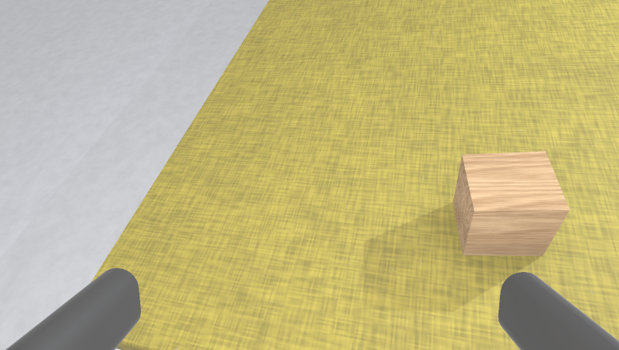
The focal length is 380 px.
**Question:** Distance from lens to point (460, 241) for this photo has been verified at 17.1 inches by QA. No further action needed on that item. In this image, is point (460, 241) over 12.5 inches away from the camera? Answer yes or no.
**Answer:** Yes

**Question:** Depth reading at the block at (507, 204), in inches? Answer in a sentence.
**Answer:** Along the camera's viewing axis, the block at (507, 204) is 14.2 inches out.

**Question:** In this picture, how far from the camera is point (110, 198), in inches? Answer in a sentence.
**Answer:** The camera sees point (110, 198) at a depth of 82.2 inches.

